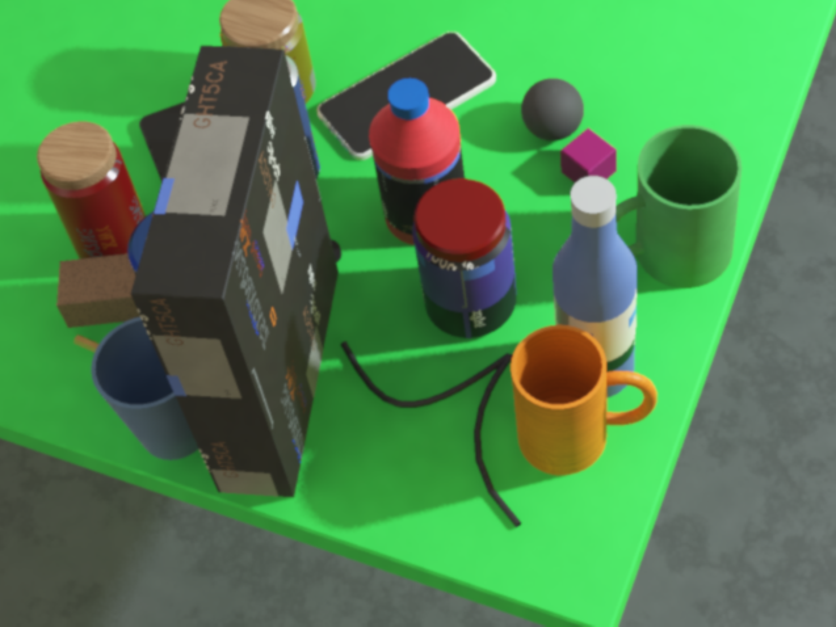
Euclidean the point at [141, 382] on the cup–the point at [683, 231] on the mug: 42 cm
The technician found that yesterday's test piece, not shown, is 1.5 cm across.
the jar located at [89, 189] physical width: 6 cm
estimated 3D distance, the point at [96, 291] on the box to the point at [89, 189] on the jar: 9 cm
